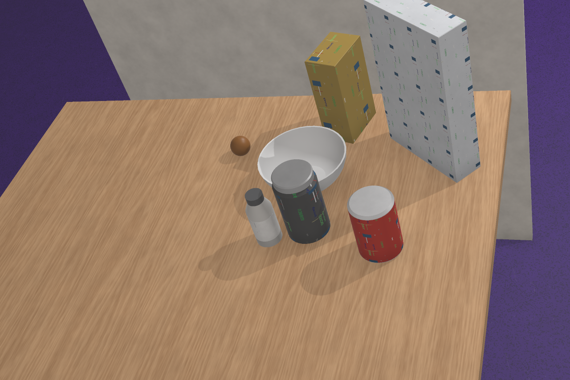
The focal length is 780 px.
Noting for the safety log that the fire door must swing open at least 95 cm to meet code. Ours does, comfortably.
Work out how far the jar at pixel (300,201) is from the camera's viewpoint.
That's 124.5 cm.
